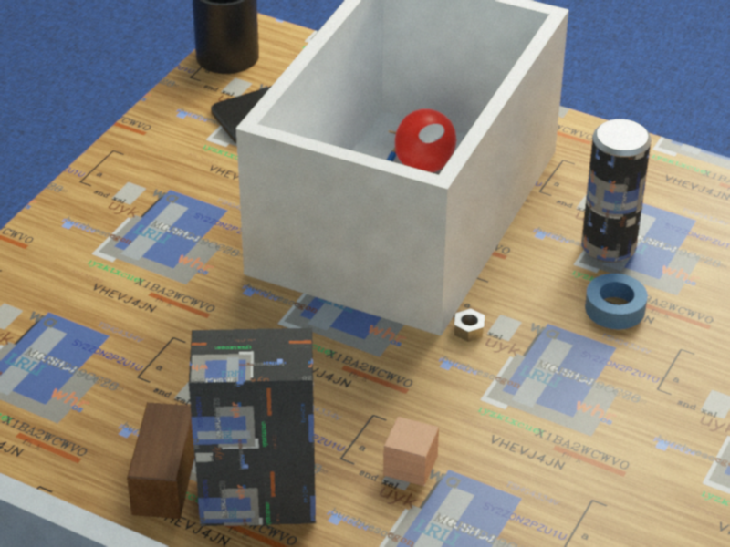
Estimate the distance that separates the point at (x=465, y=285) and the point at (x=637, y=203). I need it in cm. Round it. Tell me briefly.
18cm or so.
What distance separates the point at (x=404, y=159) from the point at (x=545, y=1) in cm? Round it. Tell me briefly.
Roughly 183cm in a straight line.
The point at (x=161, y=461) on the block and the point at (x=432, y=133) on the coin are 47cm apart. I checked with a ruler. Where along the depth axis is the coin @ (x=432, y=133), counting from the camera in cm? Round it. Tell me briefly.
The depth is 174cm.
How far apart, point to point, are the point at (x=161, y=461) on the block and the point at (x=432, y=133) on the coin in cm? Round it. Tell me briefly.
I get 47cm.
